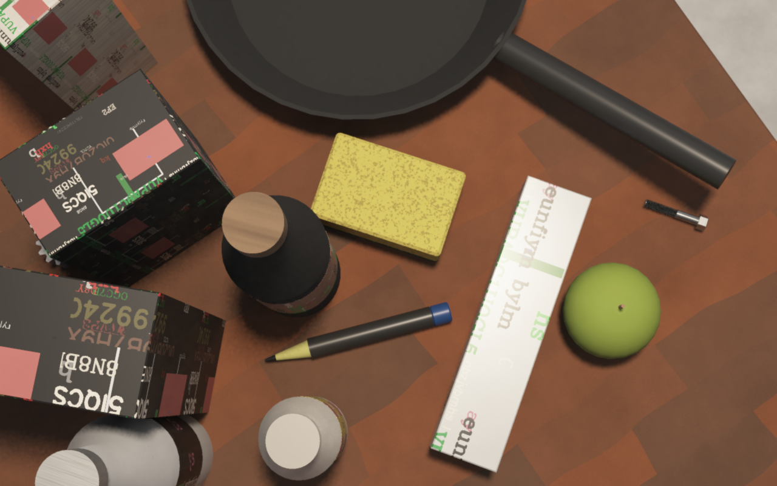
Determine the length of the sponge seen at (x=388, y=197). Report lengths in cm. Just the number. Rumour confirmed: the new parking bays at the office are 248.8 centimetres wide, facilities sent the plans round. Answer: 8.9
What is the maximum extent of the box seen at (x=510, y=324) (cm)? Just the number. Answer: 18.7
